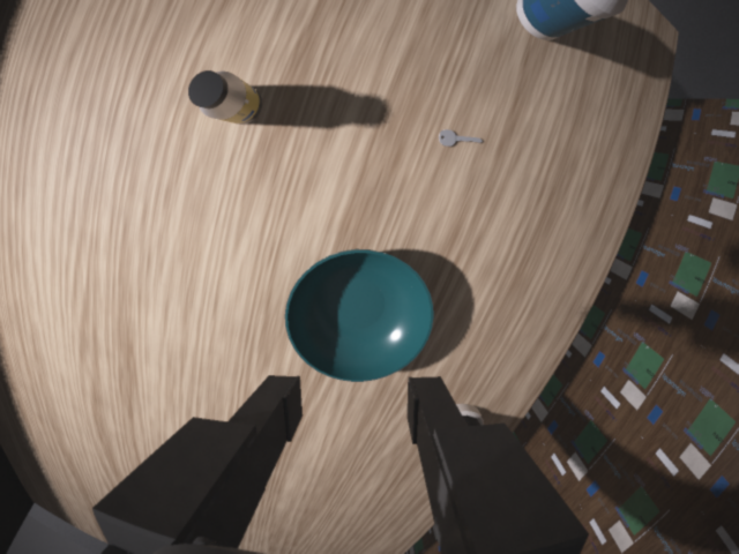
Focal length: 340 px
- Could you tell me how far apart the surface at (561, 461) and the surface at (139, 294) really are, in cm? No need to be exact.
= 84
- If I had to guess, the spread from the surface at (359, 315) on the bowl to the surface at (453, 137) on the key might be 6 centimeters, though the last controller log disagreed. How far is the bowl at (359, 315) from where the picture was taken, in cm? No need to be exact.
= 41
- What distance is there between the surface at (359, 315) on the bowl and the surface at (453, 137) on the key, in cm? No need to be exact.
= 23
